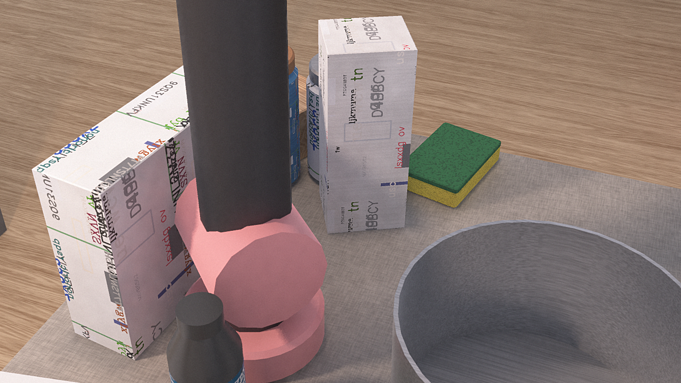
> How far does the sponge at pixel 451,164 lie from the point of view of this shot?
81.3 cm from the camera.
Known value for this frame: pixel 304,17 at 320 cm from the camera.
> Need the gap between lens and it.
That's 320 cm.
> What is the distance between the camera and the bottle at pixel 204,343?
51.4 cm.
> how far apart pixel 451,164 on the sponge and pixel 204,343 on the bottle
Straight line: 38 cm.
